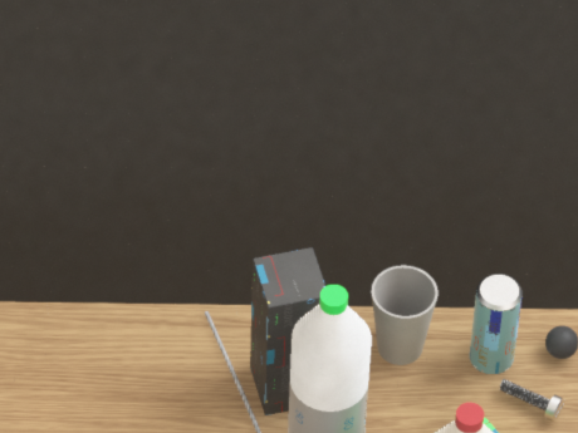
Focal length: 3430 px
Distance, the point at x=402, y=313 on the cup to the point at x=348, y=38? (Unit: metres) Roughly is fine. around 0.4 m
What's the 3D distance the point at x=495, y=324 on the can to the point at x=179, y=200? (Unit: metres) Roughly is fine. around 0.6 m
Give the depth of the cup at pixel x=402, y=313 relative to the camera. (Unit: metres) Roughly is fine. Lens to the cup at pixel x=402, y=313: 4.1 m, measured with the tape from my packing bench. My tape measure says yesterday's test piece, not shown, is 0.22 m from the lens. 4.1 m
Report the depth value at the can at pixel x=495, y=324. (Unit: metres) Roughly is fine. around 4 m
